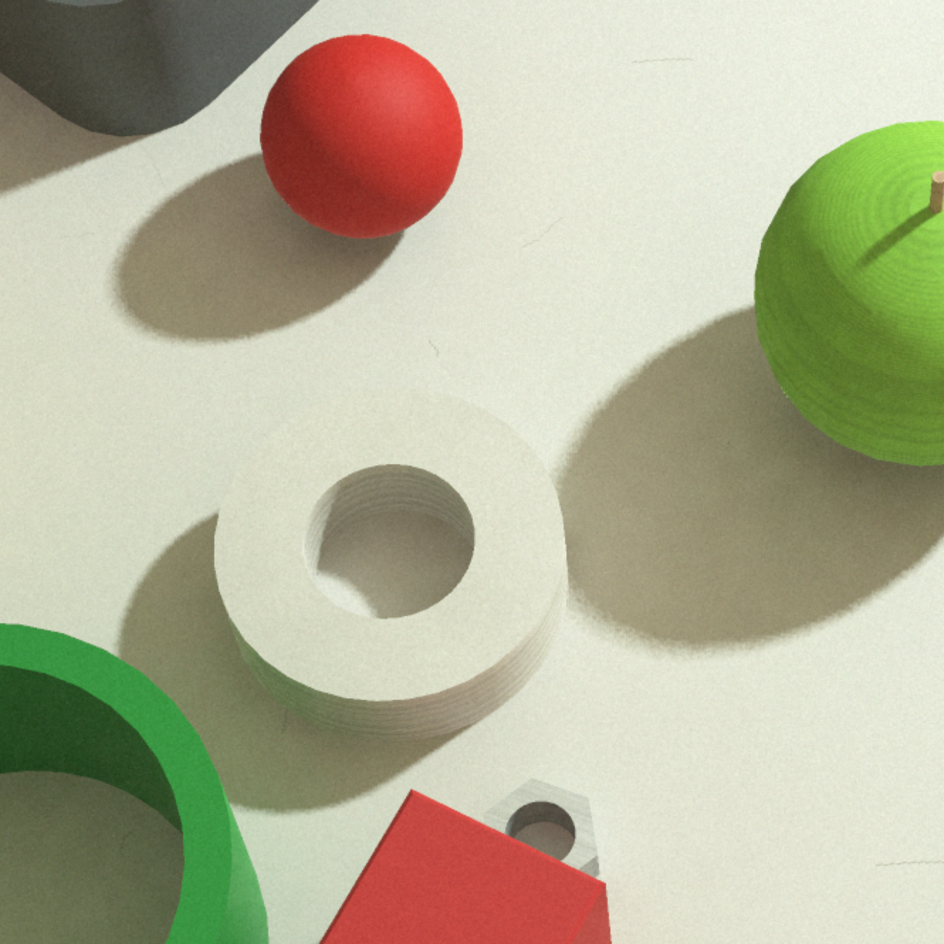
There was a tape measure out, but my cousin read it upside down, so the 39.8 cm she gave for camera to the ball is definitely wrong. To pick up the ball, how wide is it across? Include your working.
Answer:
Distance ≈ 60.4 cm
Opposite edges: (260, 136), (462, 136)
Size in the image = 462 - 260 = 202 px
Focal length ≈ 3110 px
Actual size = distance * size in the image / focal length = 60.4 * 202 / 3110 = 3.9 cm
